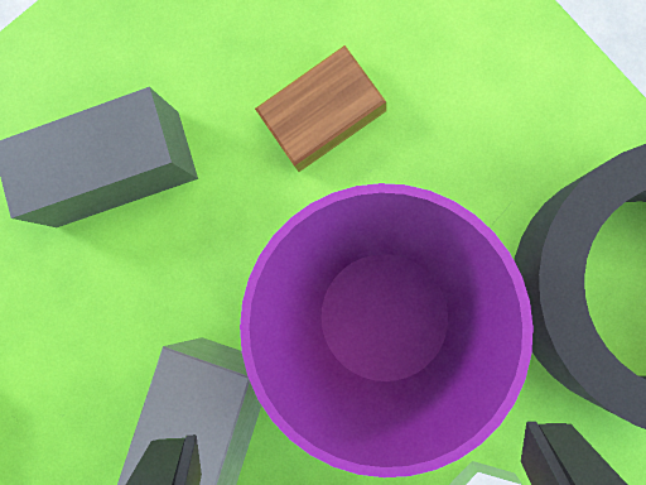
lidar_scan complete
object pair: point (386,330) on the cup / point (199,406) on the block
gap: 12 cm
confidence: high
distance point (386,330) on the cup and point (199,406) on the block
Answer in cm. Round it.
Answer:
12 cm
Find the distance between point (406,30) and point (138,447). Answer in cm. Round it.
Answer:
approx. 29 cm
